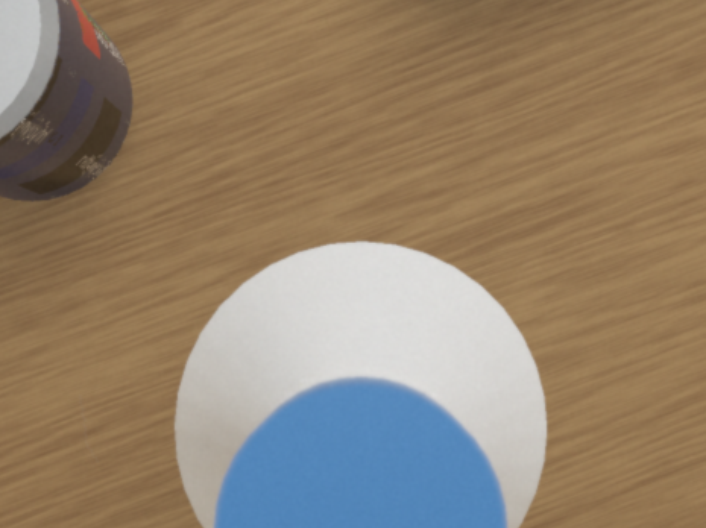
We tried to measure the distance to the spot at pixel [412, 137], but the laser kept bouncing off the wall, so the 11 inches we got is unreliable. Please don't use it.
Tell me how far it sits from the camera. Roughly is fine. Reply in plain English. The spot at pixel [412, 137] has a depth from the camera of 17 inches.
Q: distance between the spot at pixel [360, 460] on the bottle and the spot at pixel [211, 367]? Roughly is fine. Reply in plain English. The vector from the spot at pixel [360, 460] on the bottle to the spot at pixel [211, 367] has a length of 4 inches.
